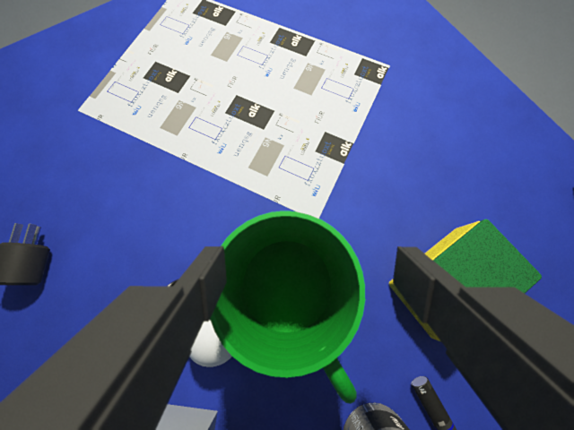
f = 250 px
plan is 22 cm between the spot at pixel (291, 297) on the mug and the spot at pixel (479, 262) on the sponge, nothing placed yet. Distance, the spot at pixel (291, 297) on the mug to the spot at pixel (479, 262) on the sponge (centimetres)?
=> The straight-line distance between the spot at pixel (291, 297) on the mug and the spot at pixel (479, 262) on the sponge is 15.6 cm.
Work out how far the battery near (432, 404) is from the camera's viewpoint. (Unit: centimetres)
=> The battery near (432, 404) is at a depth of 19.5 cm.
